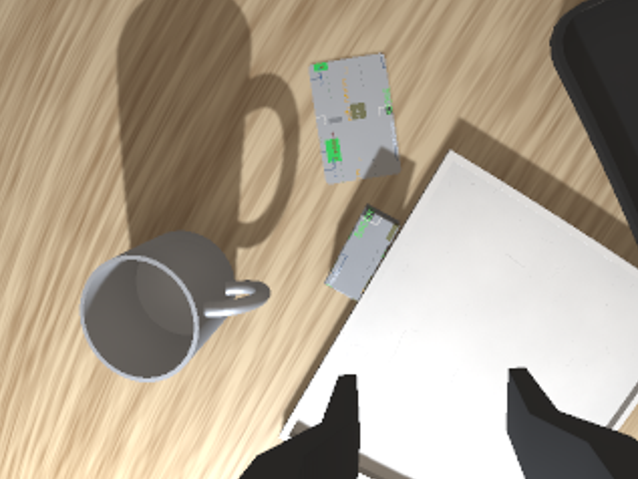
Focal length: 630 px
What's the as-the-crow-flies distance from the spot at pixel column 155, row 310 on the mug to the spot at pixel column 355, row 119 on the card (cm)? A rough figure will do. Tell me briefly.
Around 21 cm.
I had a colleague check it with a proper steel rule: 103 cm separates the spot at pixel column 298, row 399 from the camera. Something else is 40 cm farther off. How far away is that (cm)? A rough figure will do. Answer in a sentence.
That comes to 143 cm.
